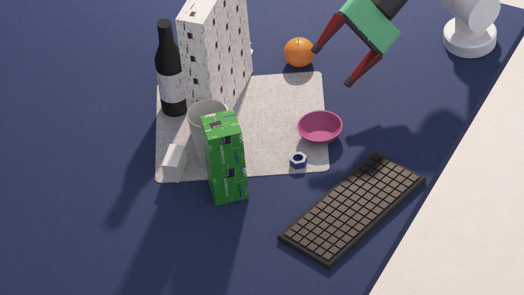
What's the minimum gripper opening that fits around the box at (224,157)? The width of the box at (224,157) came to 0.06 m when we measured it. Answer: 0.06 m
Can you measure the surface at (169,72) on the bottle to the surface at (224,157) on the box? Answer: 0.21 m
